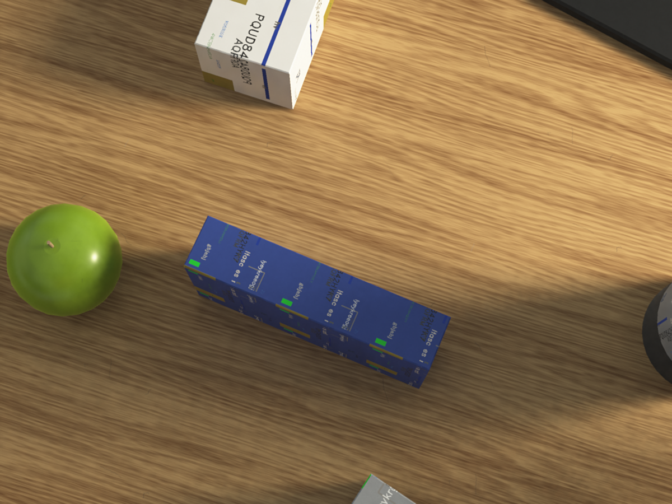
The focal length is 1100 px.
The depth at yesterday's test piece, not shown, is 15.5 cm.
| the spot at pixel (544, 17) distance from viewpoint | 88.5 cm. |
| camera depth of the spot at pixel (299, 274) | 73.6 cm. |
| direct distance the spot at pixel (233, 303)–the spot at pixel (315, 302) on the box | 8.6 cm. |
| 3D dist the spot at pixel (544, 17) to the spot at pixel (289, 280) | 32.5 cm. |
